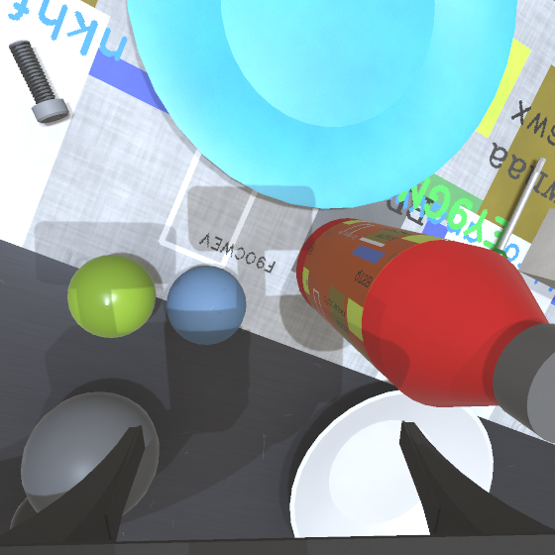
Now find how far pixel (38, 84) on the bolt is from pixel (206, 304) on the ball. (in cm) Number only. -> 13.2
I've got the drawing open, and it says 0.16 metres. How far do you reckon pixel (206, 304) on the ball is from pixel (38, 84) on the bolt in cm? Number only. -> 16
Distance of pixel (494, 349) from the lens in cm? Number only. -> 15.9
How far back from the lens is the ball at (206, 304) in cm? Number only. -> 26.8
